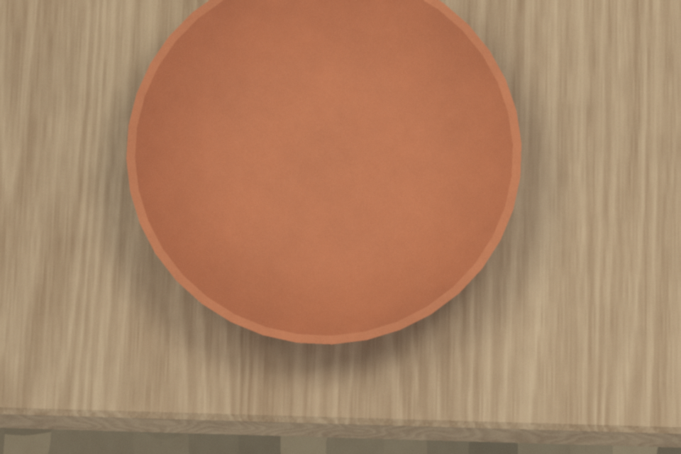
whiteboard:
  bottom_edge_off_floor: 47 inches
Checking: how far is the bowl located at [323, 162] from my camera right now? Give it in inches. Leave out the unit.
41.6
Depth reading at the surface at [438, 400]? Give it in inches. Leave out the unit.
41
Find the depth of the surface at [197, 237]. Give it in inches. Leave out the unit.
41.1
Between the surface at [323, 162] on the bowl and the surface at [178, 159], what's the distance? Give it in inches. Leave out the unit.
2
